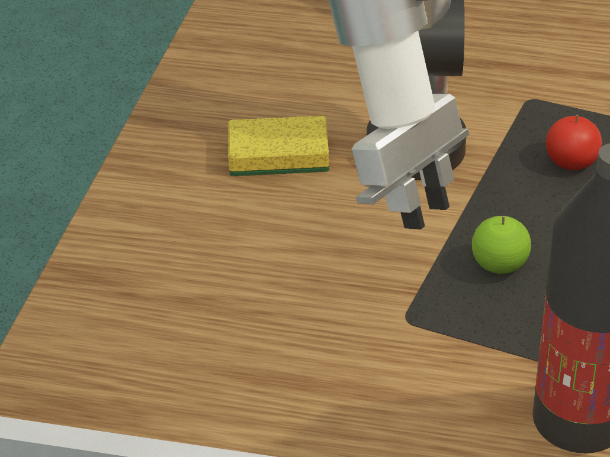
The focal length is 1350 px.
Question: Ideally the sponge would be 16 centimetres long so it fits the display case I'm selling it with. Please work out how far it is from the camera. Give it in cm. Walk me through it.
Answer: Actual size ~ 11.4 cm
Edge pixels: (228, 148), (327, 143)
Apparent size = sqrt((327 - 228)**2 + (148 - 143)**2) = 99 px
Distance from the camera = focal length * actual size / apparent size = 1350 * 11.4 / 99 = 155.5 cm
